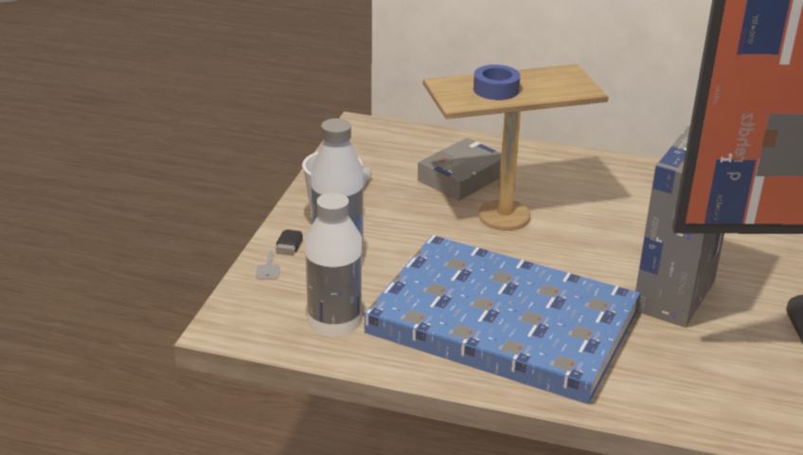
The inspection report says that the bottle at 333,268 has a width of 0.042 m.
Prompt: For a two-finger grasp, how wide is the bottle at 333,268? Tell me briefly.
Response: 0.042 m

